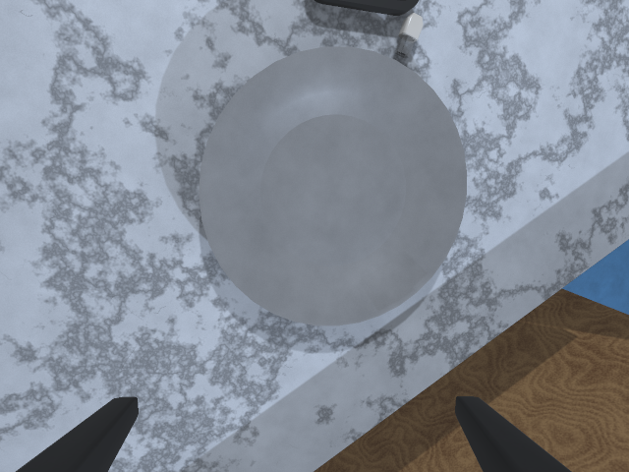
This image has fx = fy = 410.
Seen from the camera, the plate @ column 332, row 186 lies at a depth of 14.6in.
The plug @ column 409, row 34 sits 13.8in from the camera.
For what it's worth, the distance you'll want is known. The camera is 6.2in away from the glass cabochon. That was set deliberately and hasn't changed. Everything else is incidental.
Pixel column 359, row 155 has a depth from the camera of 14.6in.
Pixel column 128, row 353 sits 14.2in from the camera.
